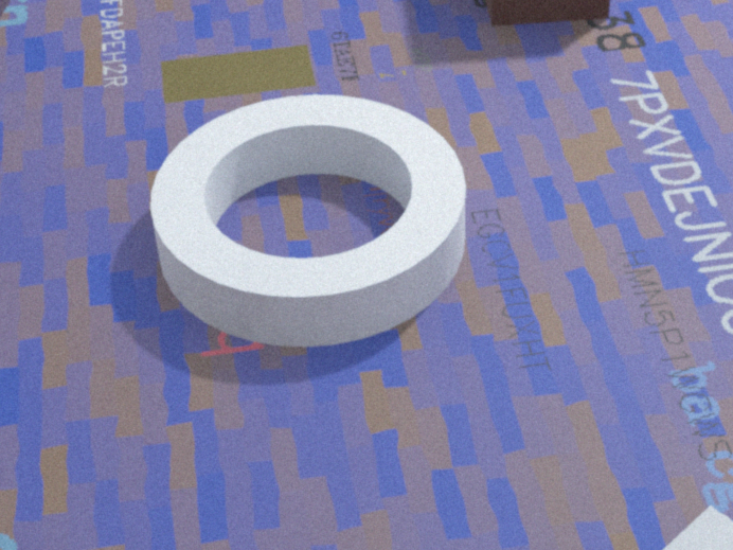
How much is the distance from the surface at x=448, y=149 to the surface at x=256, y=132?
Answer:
2.9 inches.
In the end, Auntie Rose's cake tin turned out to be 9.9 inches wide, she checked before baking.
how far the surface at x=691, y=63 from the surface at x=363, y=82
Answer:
5.5 inches.
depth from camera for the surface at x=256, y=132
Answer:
23.1 inches.
